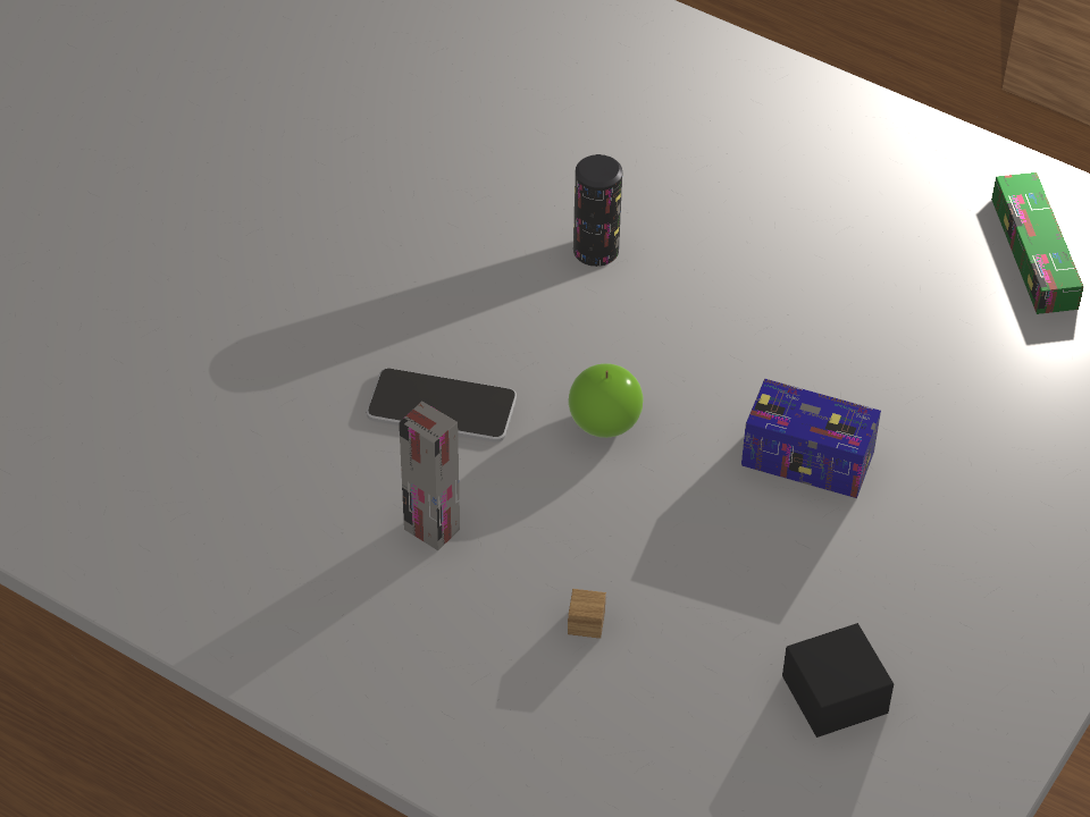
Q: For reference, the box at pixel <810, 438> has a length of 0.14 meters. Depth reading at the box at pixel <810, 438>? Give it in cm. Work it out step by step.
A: Actual size = 14.0 cm, as given
Edges: (748, 420), (872, 455)
Size in the image = √((872 - 748)² + (455 - 420)²) = 129 px
Focal length ≈ 2570 px
Distance = focal length × actual size / size in the image = 2570 × 14.0 / 129 = 278.9 cm
